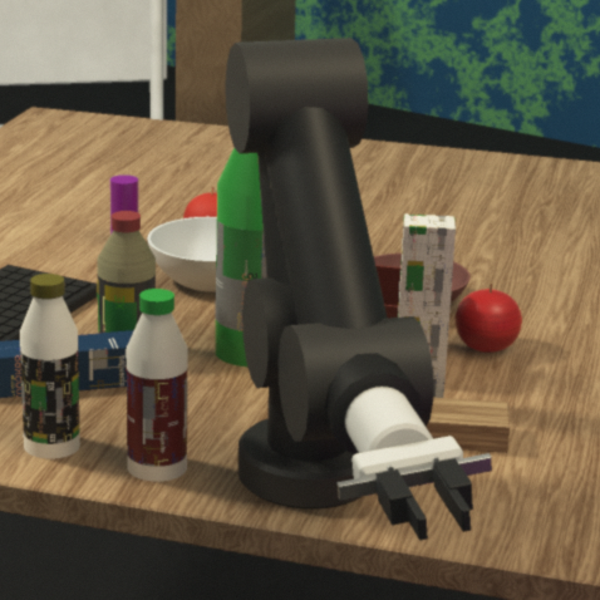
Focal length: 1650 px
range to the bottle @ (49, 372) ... 148 cm.
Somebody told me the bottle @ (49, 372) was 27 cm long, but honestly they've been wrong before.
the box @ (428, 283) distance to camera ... 156 cm.
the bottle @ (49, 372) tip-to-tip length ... 17 cm.
